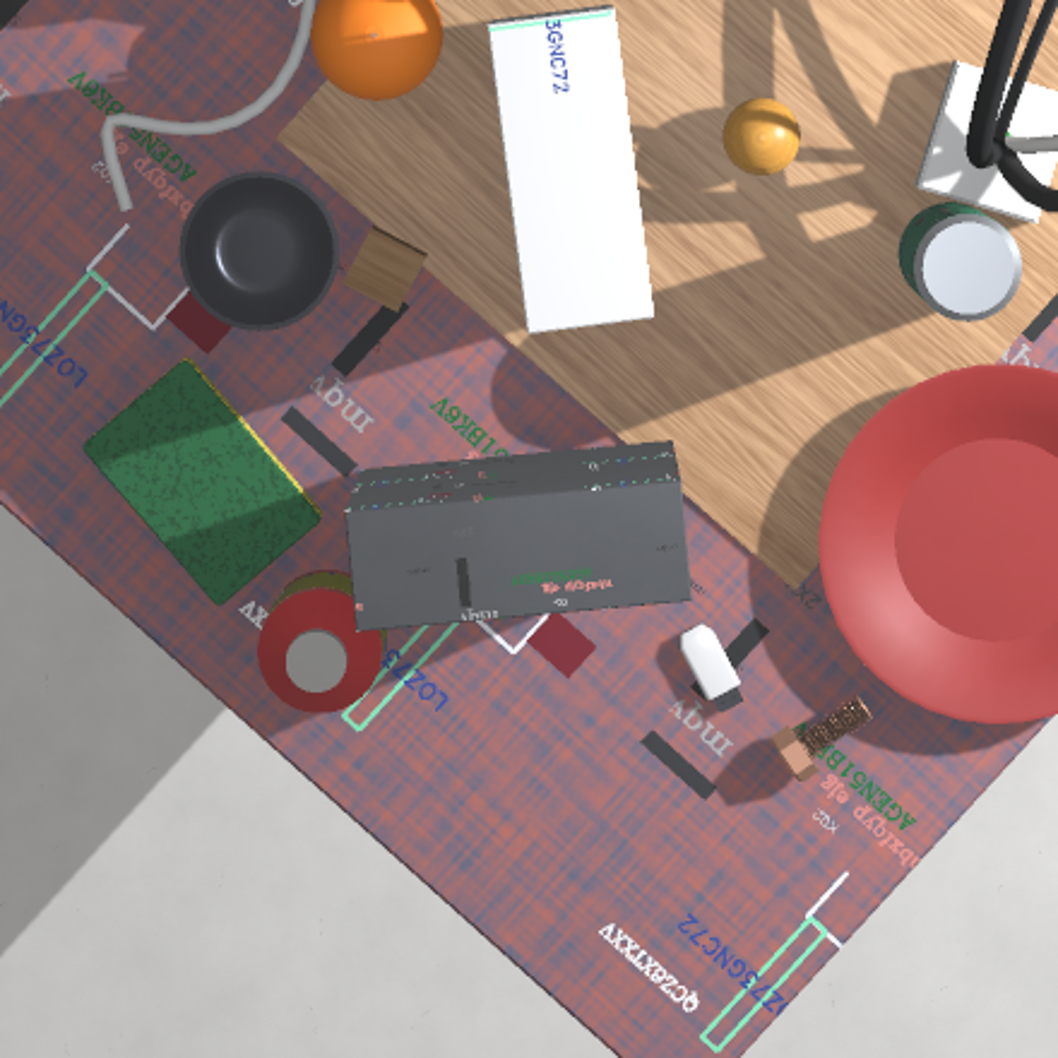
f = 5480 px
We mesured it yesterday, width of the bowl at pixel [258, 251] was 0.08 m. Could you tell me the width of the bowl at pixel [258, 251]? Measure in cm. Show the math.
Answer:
Actual size = 8.0 cm (given)
There's nothing to calculate: the width is 8.0 cm.
